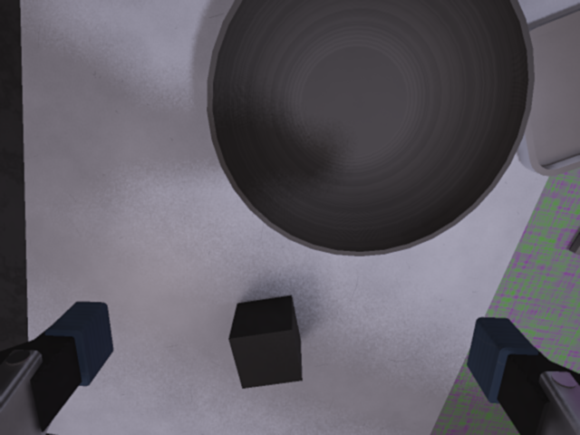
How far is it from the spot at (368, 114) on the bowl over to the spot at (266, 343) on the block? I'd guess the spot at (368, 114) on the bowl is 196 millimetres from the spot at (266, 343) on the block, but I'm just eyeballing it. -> 166 millimetres
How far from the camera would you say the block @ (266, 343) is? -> 261 millimetres
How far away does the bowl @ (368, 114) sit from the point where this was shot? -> 247 millimetres
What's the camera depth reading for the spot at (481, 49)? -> 211 millimetres
